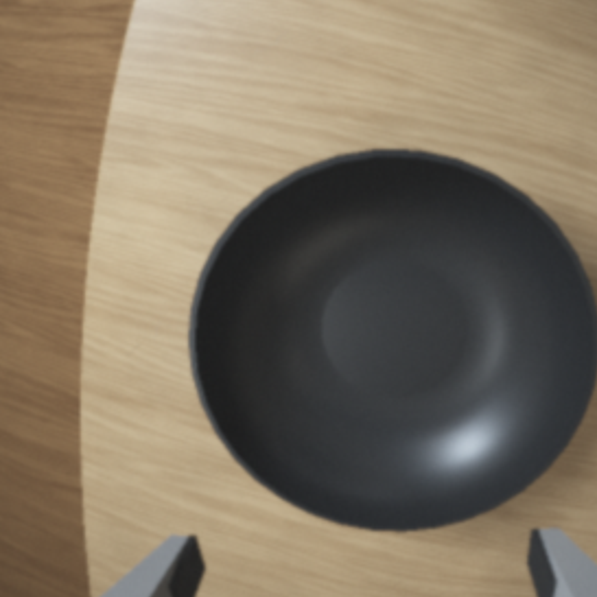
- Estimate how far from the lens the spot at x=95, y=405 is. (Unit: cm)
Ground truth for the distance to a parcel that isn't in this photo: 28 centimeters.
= 32.1
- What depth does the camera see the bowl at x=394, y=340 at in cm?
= 26.9
